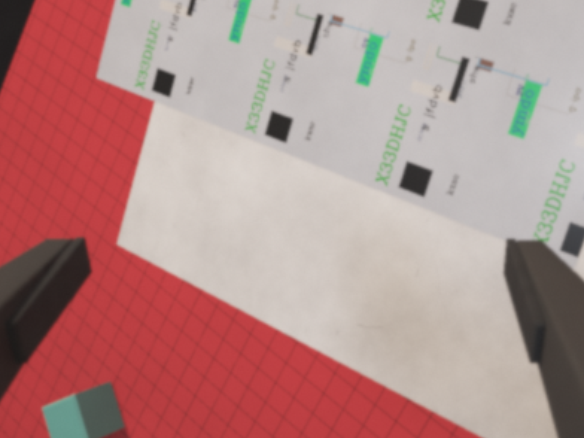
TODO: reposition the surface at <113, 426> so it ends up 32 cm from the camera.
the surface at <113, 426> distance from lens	42 cm
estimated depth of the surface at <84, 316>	44 cm
